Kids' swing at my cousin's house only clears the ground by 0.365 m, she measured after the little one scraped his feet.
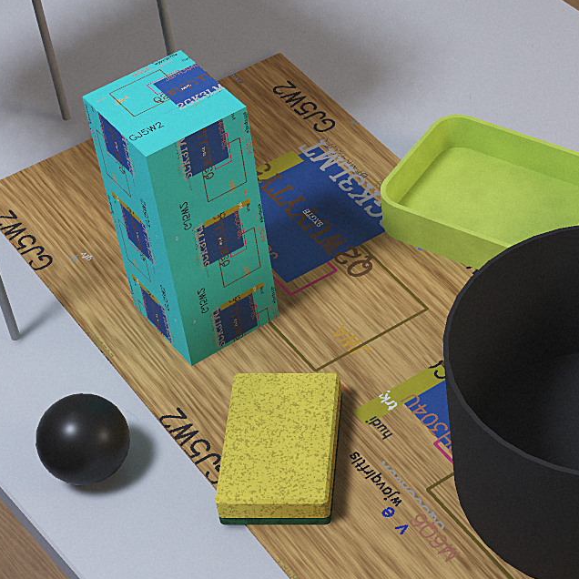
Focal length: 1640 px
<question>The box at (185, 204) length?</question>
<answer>roughly 0.196 m</answer>
